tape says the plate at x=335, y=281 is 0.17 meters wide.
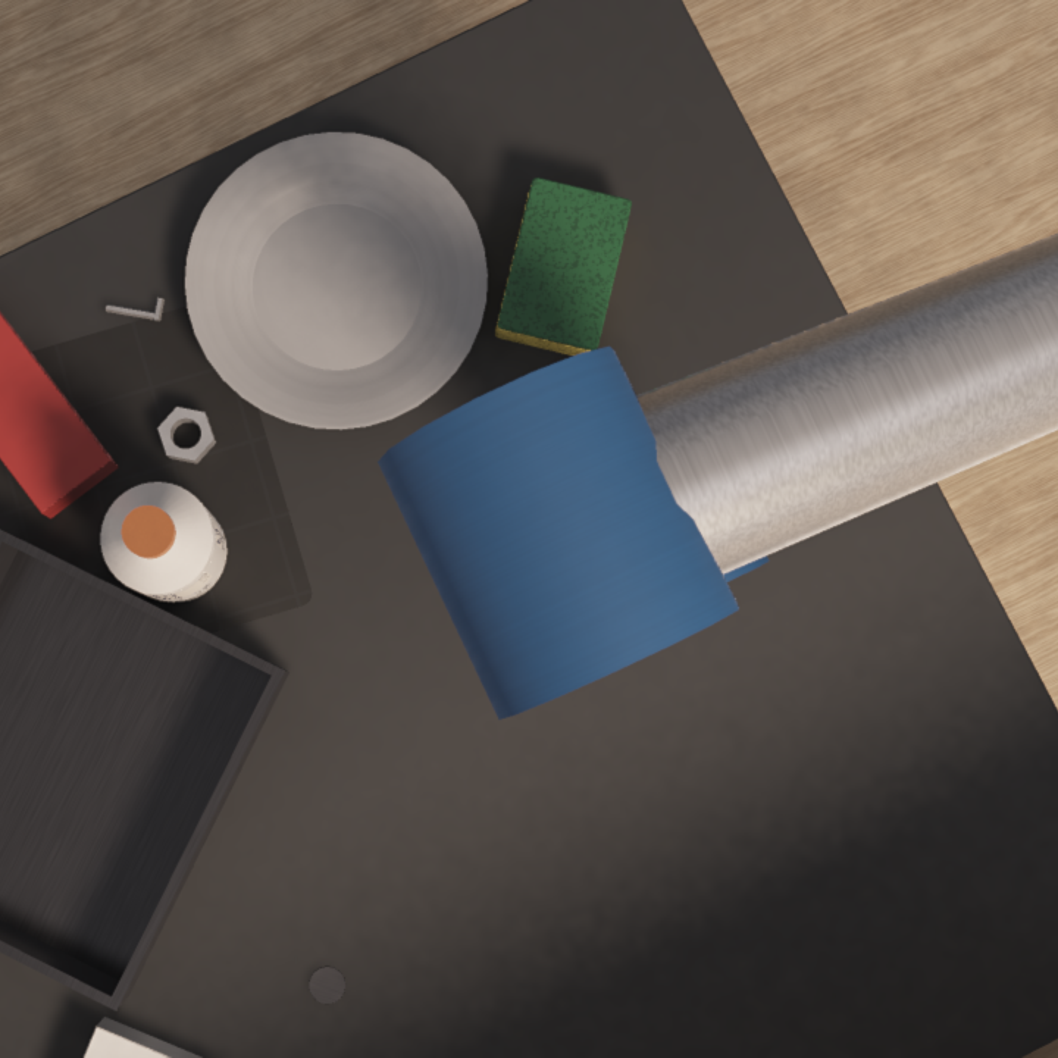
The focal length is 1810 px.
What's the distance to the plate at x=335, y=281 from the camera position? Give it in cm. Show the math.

Real size: about 17.0 cm (given)
Edges: (230, 386), (441, 175)
Size in the image = sqrt((441 - 230)^2 + (386 - 175)^2) = 298 px
Depth = focal length * real size / size in the image = 1810 * 17.0 / 298 = 103.3 cm
